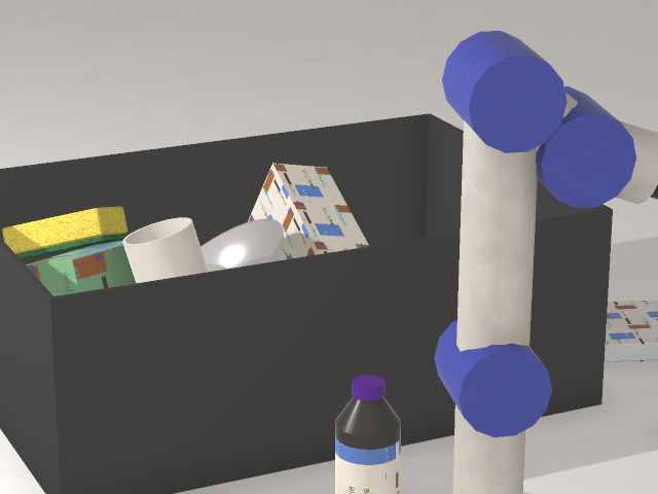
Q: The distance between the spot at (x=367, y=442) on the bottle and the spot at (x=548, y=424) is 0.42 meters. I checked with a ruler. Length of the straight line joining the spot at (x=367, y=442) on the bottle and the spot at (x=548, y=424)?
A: 0.42 meters
